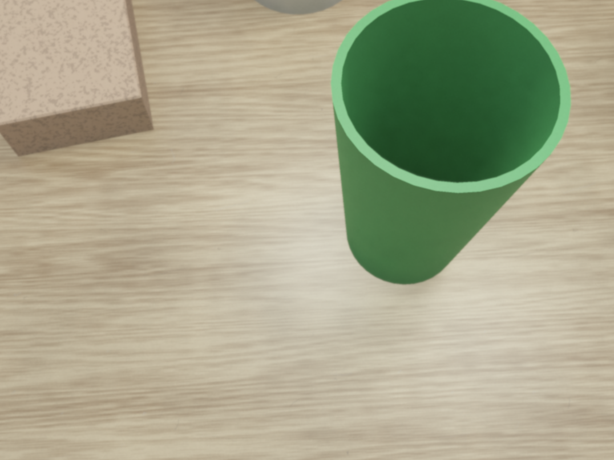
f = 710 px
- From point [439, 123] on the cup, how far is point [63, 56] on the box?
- 16.7 cm
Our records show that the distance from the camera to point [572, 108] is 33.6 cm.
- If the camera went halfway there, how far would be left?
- That comes to 16.8 cm.
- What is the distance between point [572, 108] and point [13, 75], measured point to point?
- It comes to 25.4 cm.
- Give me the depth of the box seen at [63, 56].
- That's 31.2 cm.
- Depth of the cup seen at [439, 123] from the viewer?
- Depth: 27.4 cm.
